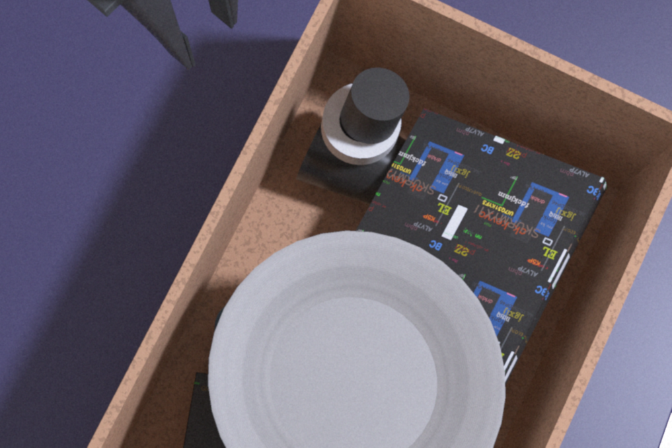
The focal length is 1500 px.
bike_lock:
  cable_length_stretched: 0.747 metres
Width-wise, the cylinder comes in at 0.039 metres.
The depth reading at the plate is 0.989 metres.
